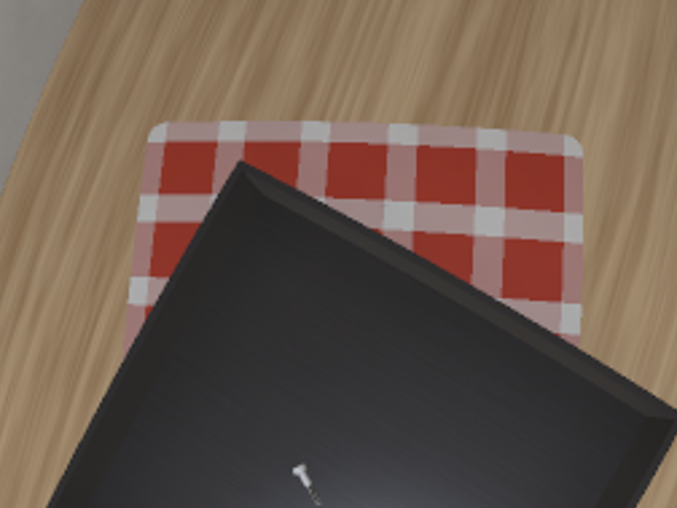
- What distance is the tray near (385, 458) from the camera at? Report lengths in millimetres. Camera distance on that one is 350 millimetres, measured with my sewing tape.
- 350 mm
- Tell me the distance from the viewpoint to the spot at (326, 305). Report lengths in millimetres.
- 370 mm
